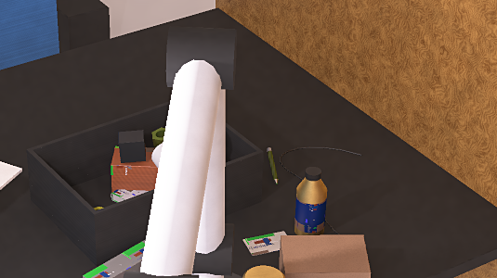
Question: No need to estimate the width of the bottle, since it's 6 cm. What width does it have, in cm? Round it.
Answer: 6 cm

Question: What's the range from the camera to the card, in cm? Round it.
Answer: Around 282 cm

